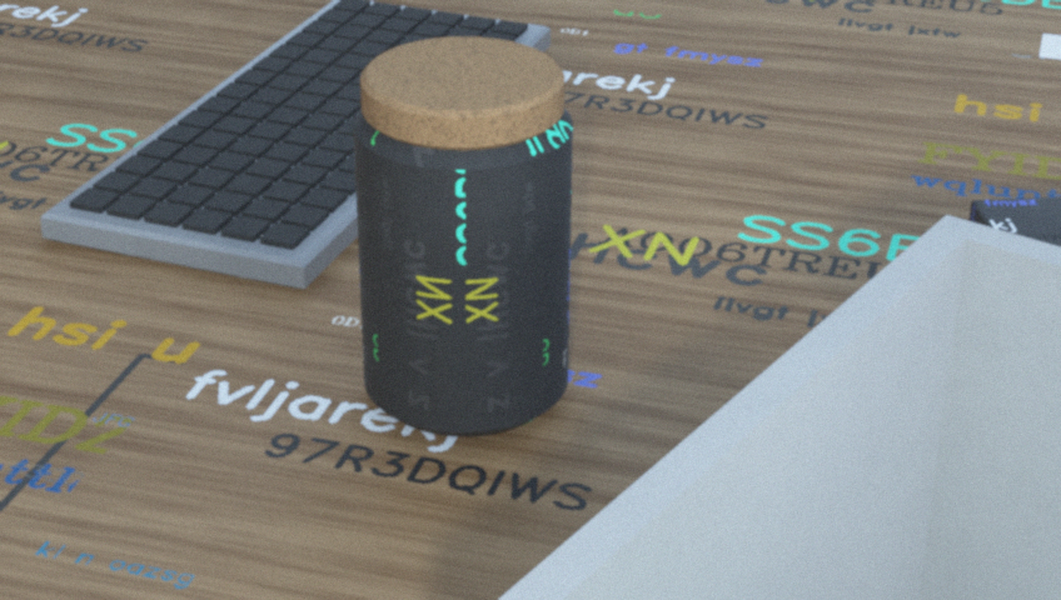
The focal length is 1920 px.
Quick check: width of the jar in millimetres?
77

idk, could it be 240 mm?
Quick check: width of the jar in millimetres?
77

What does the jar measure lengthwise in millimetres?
148

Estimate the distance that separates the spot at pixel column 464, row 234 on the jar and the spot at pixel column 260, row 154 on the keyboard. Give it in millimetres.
257

